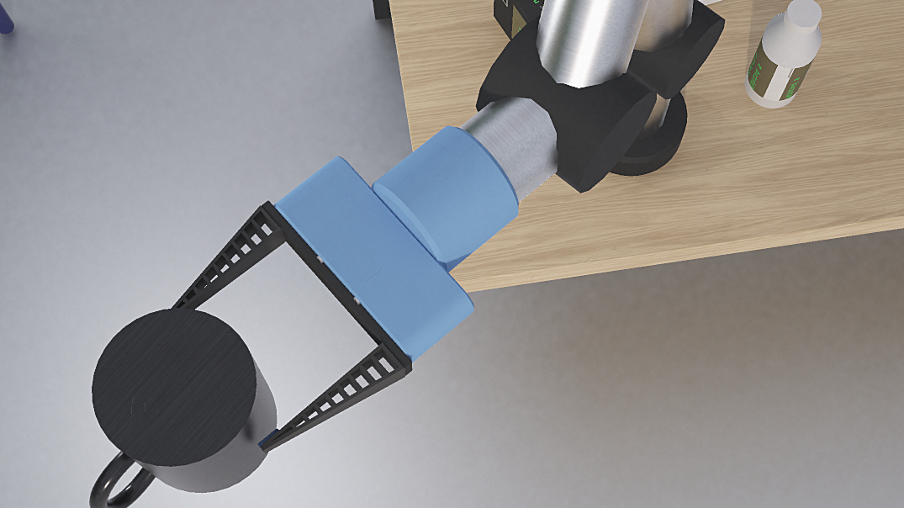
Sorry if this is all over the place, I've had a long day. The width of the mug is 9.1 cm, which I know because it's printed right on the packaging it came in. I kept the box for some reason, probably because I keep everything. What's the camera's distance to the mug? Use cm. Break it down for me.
True size ≈ 9.1 cm (from the question)
Edges: (99, 422), (265, 382)
Size in pixels = √((265 − 99)² + (422 − 382)²) = 171 px
Focal length ≈ 1240 px
Distance from the camera = focal length × true size ÷ size in pixels = 1240 × 9.1 ÷ 171 = 66.0 cm
